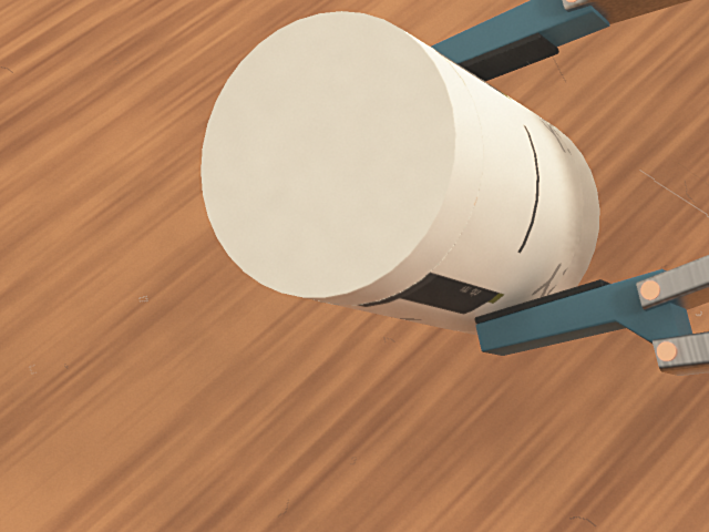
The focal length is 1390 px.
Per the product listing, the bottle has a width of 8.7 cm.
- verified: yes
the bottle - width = 8.7 cm
